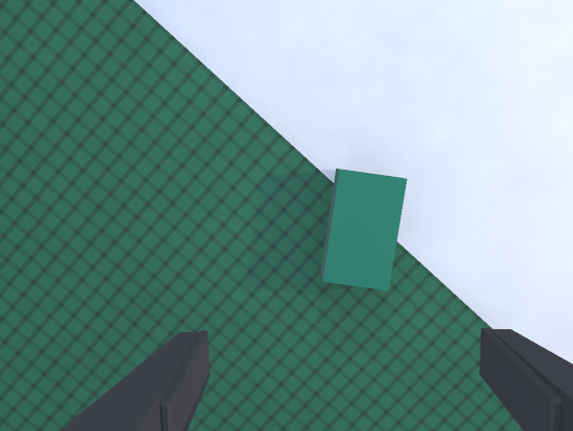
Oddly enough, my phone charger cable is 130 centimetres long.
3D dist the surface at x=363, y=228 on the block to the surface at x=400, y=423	11 centimetres
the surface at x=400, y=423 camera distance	25 centimetres
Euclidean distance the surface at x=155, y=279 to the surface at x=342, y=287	10 centimetres
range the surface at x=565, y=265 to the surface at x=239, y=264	17 centimetres
